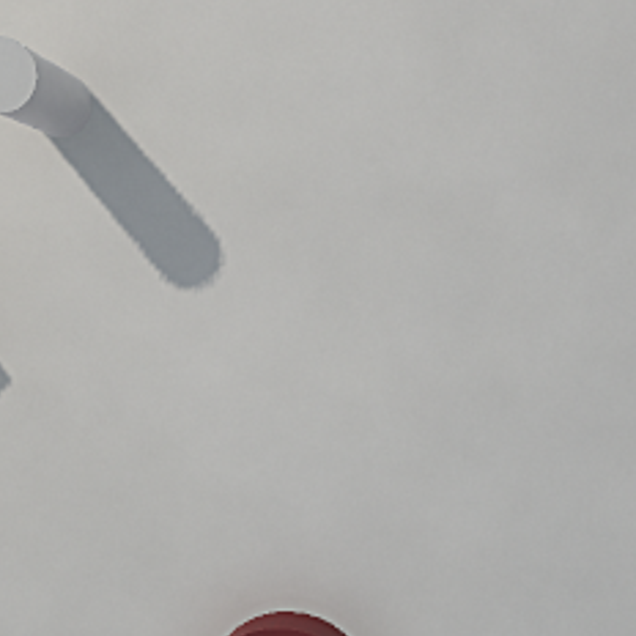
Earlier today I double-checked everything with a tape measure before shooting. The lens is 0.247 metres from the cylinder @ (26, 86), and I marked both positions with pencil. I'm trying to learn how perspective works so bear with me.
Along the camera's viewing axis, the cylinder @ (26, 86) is 0.247 metres out.
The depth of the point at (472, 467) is 0.272 metres.
